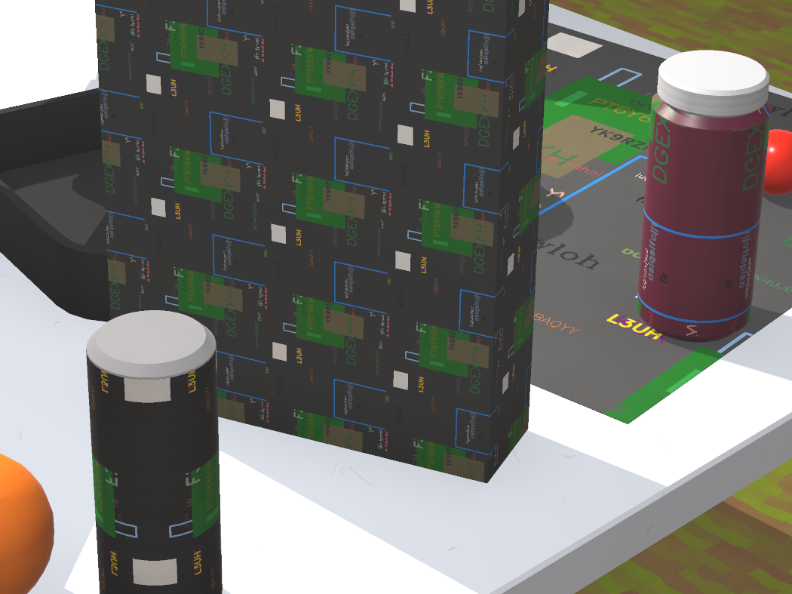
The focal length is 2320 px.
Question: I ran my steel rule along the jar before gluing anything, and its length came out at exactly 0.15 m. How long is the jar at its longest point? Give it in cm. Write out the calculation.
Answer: Physical span = 15.0 cm (your figure)
So the length is 15.0 cm.
